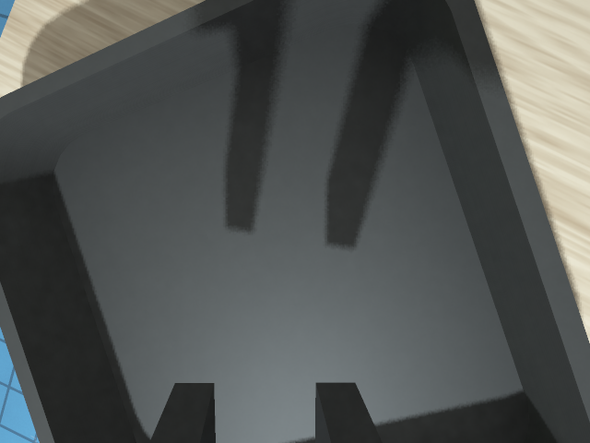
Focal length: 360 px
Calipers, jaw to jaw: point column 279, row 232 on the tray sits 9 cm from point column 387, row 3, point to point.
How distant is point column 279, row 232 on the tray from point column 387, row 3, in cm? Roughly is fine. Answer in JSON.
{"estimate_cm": 9}
